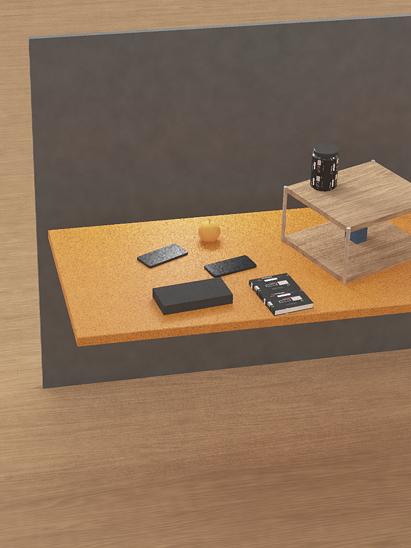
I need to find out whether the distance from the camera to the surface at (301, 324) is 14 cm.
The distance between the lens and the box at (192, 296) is 407 cm.
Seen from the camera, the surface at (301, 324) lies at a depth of 512 cm.
